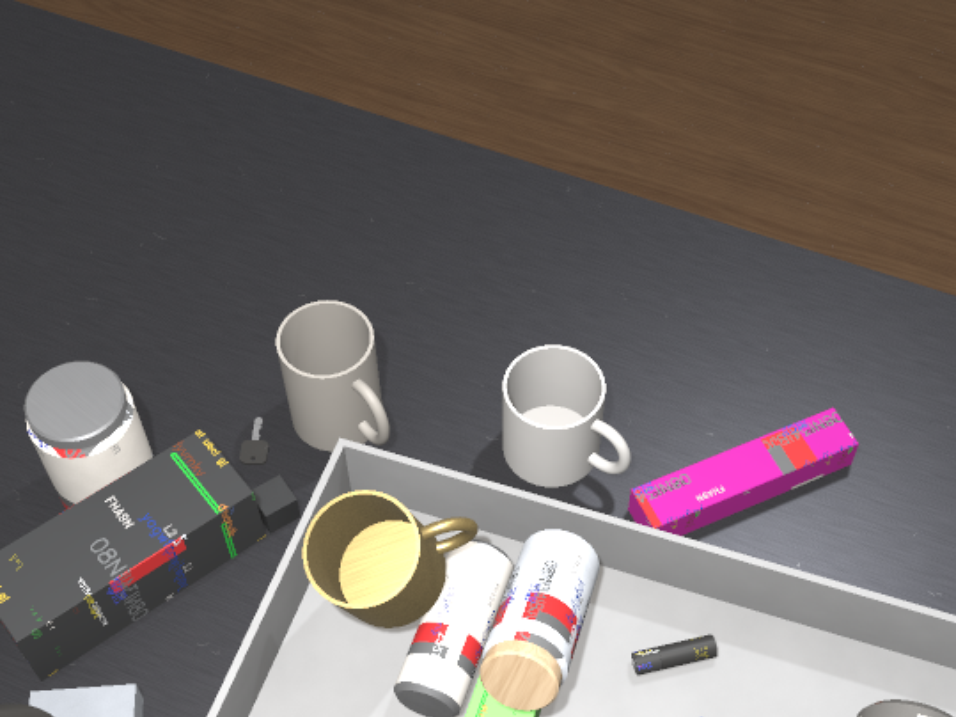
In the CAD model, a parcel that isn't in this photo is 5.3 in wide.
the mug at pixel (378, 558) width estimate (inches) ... 4
